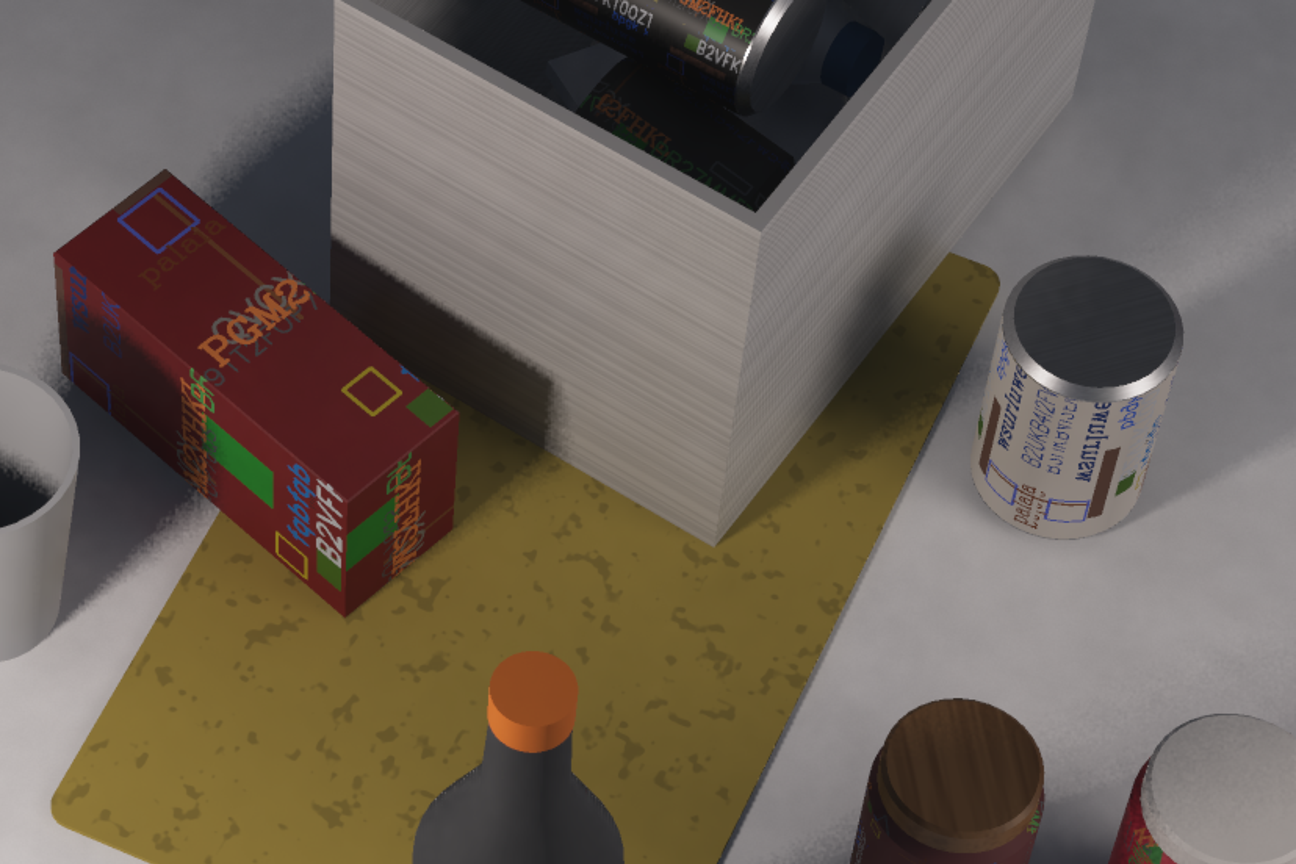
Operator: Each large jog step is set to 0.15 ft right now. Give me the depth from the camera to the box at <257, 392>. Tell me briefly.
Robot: 6 ft, roughly.
